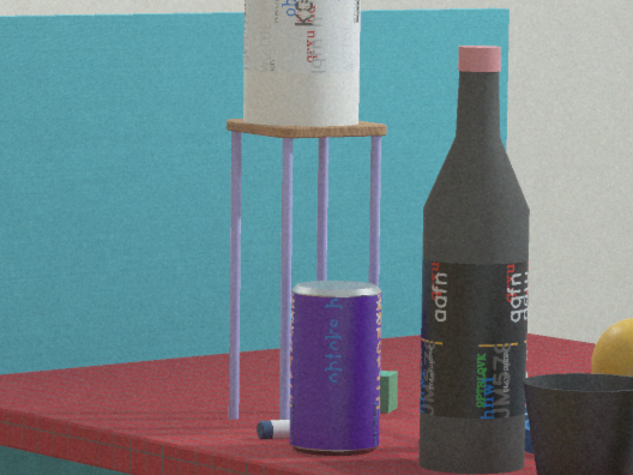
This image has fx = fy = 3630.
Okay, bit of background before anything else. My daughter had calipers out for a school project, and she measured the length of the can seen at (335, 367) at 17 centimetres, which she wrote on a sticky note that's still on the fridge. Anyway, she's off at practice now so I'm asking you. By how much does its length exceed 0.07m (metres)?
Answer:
0.1m
